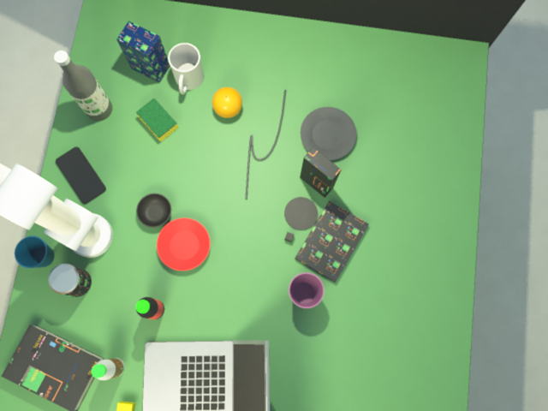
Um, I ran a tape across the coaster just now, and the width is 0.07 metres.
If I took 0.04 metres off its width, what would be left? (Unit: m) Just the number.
0.03

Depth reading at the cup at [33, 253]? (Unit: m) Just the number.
1.18

